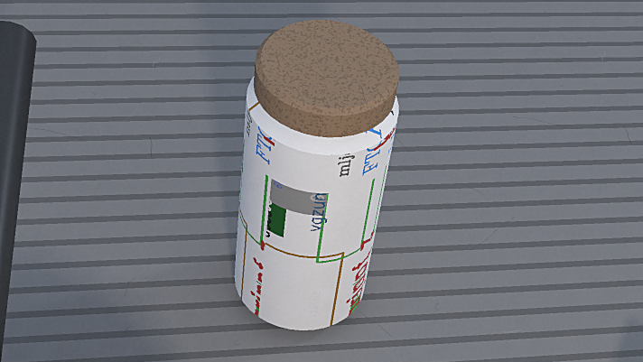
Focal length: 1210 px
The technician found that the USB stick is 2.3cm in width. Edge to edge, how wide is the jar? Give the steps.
Distance from the camera: about 49.3 cm
Edge pixels: (241, 170), (384, 179)
Size in the image = sqrt((384 - 241)^2 + (179 - 170)^2) = 143 px
Real size = distance from the camera * size in the image / focal length = 49.3 * 143 / 1210 = 5.8 cm
